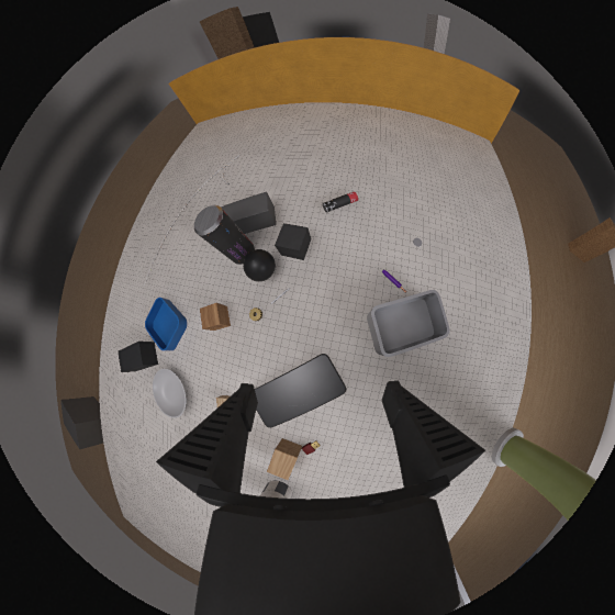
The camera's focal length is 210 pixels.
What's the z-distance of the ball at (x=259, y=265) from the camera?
325 millimeters
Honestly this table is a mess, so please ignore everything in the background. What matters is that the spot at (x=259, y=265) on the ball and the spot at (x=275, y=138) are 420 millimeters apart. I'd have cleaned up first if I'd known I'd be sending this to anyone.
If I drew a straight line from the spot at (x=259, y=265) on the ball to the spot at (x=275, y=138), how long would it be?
420 millimeters
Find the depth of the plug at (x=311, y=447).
300 millimeters
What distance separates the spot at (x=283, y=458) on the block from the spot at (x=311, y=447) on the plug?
53 millimeters
